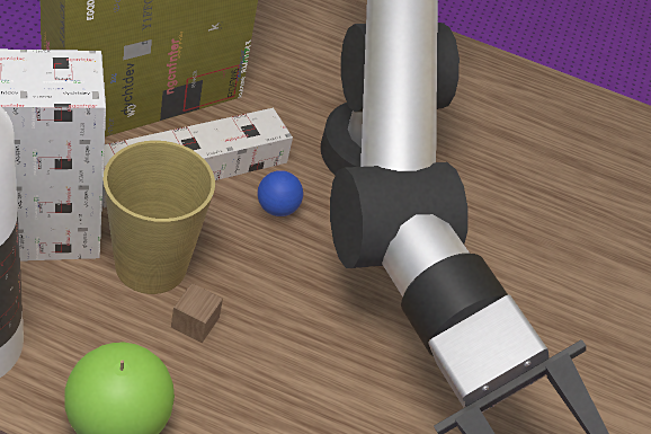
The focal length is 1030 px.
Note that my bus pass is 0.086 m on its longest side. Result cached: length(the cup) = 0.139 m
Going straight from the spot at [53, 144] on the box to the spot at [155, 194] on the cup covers 0.135 m.
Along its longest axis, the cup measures 0.139 m.
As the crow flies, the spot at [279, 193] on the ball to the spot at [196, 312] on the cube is 0.166 m.
